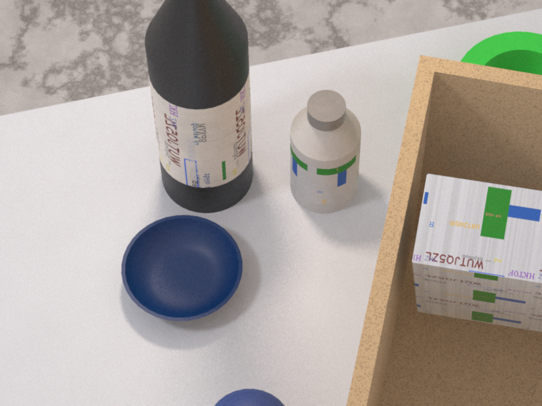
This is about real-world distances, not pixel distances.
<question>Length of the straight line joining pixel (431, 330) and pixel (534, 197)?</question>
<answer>23.3 cm</answer>
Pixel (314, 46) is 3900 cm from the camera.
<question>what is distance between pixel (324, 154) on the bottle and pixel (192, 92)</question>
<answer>13.1 cm</answer>
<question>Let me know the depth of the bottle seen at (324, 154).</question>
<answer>127.1 cm</answer>
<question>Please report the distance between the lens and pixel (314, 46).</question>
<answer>Roughly 253.8 cm. The 3900 cm figure must have the wrong number or unit.</answer>
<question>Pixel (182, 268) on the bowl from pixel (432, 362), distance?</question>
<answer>21.3 cm</answer>
